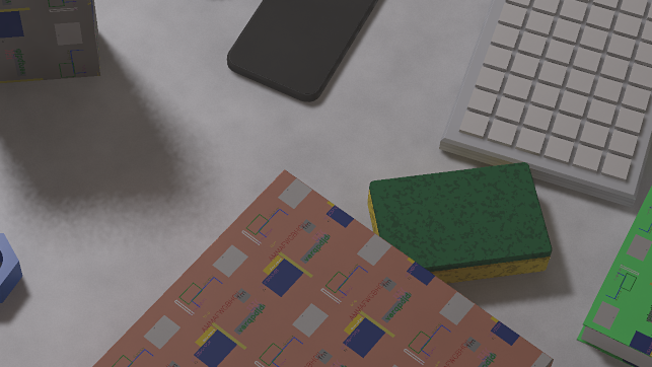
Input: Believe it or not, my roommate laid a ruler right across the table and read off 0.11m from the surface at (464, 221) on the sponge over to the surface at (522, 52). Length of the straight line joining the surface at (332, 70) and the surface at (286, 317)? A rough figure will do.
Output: 0.17m
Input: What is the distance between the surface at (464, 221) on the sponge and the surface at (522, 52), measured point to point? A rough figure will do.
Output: 0.11m
